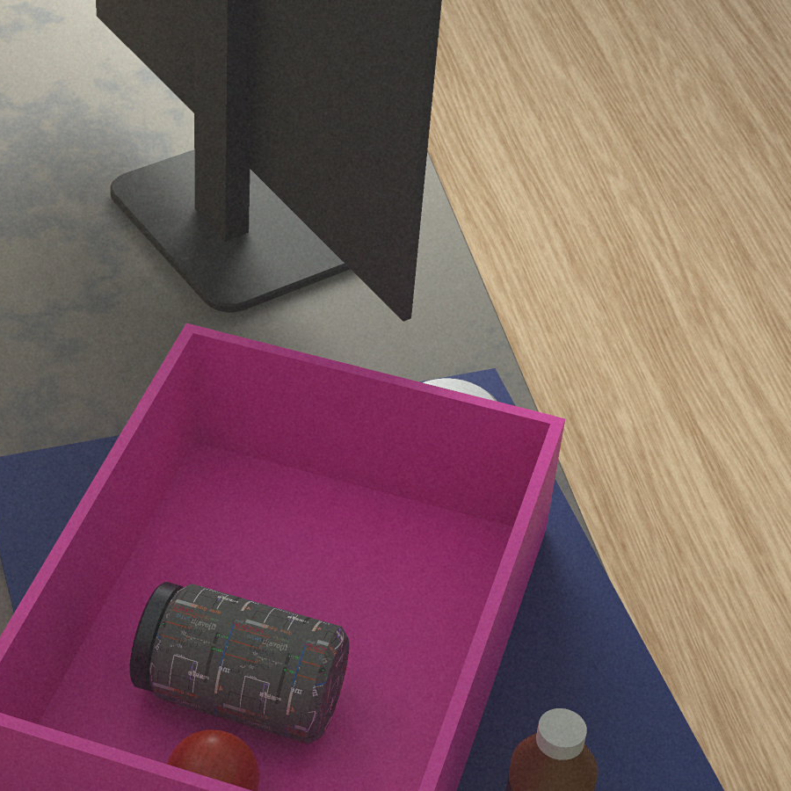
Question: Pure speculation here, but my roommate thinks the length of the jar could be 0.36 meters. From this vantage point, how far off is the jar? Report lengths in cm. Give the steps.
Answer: True span ≈ 14.7 cm
Edges: (137, 631), (340, 689)
Span in the image = √((340 - 137)² + (689 - 631)²) = 211 px
Focal length ≈ 1940 px
Distance = focal length × true span / span in the image = 1940 × 14.7 / 211 = 135.2 cm
